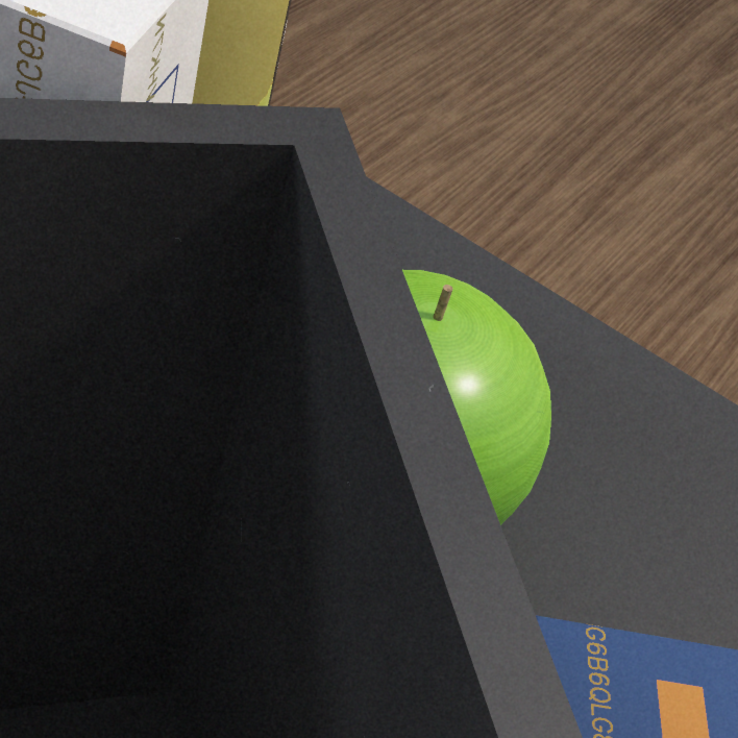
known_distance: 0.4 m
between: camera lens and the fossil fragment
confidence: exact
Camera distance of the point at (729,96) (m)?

2.472 m.

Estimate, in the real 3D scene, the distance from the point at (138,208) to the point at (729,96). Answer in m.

2.358 m.

